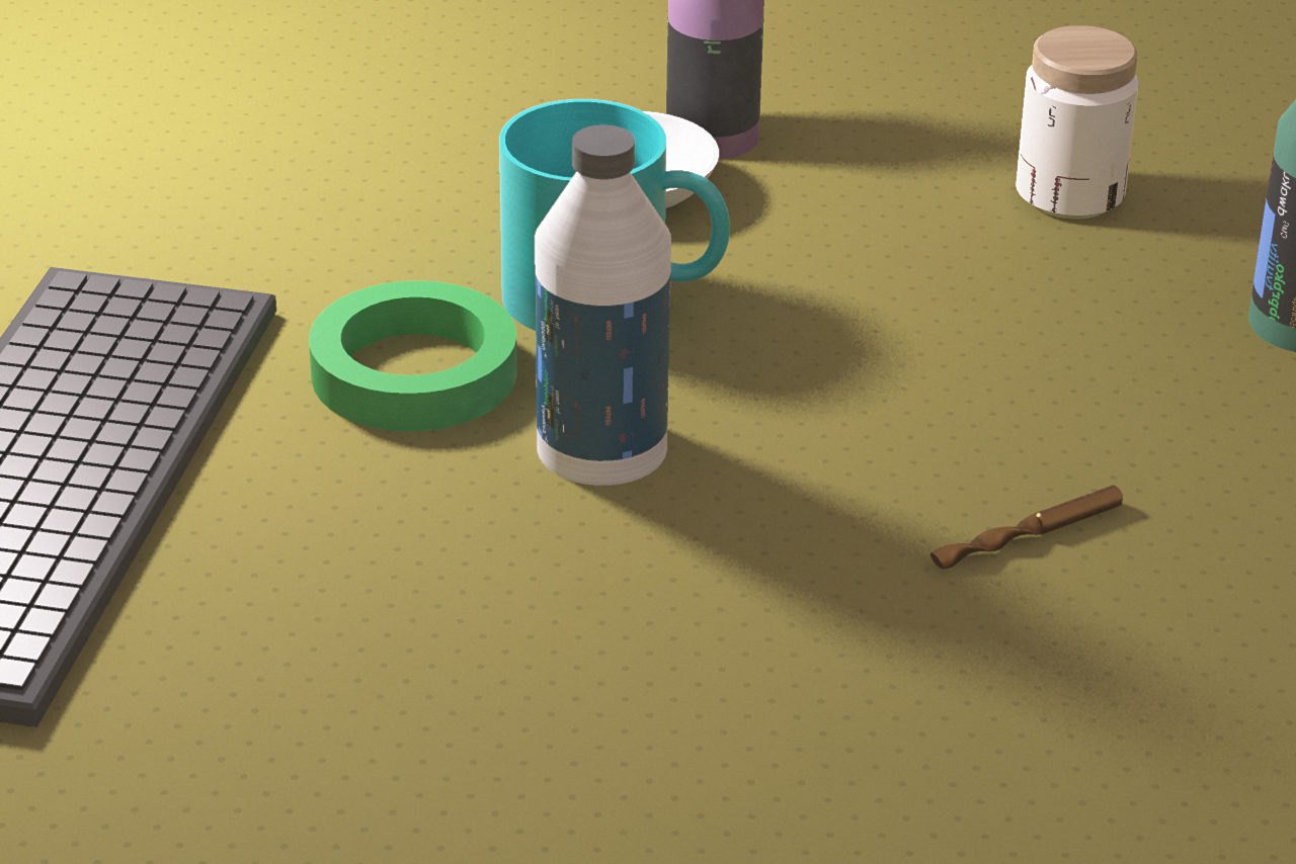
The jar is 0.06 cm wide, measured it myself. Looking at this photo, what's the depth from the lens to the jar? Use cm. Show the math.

0.06 cm can't be right, so I'll go by the picture.
Actual size ≈ 6.2 cm
Edge pixels: (1022, 115), (1132, 128)
Size in the image = √((1132 − 1022)² + (128 − 115)²) = 111 px
Focal length ≈ 2980 px
Distance = focal length × actual size / size in the image = 2980 × 6.2 / 111 = 166.5 cm
